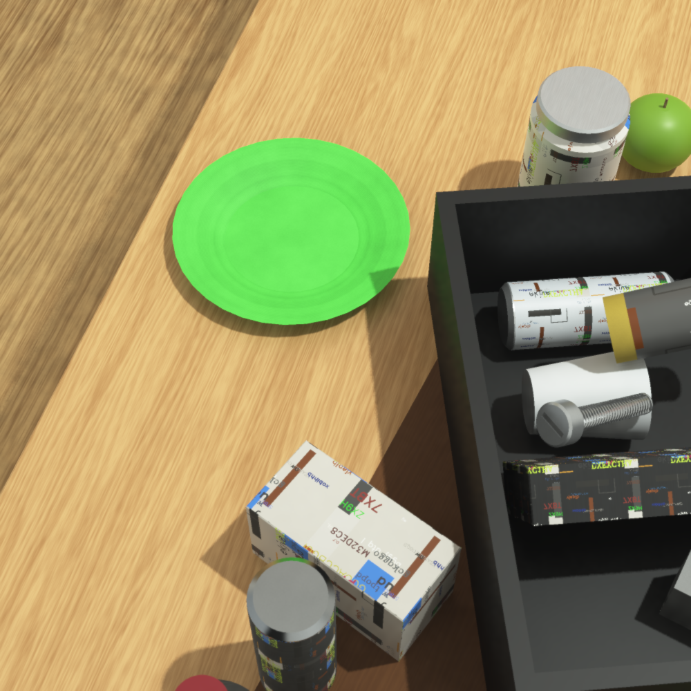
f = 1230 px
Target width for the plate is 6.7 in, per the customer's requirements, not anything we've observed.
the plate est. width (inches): 7.8
